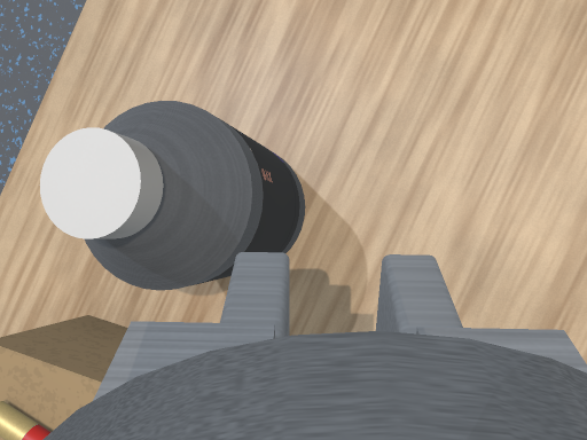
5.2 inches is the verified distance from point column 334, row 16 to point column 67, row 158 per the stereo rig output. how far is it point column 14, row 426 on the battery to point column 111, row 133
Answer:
About 4 inches
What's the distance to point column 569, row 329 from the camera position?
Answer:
About 7.2 inches
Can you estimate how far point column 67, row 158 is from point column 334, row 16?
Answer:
5.2 inches
